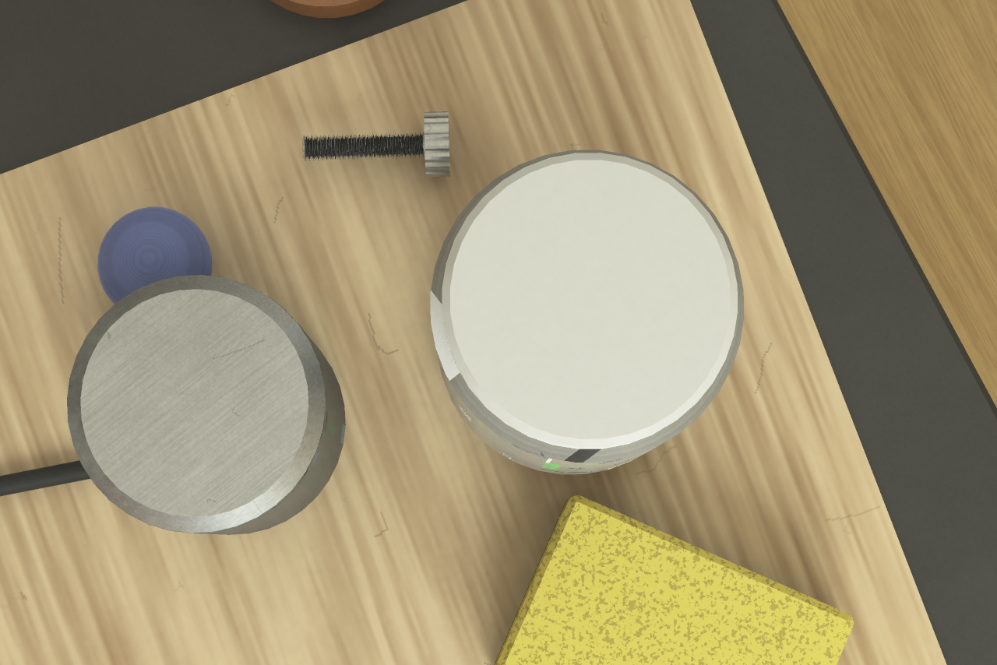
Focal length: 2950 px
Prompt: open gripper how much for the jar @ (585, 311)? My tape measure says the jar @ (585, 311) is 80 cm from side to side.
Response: I think there's been a mix-up: it looks like 80 mm, not 80 cm.

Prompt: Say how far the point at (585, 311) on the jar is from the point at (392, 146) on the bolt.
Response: 161 mm

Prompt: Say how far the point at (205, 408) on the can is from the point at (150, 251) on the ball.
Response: 104 mm

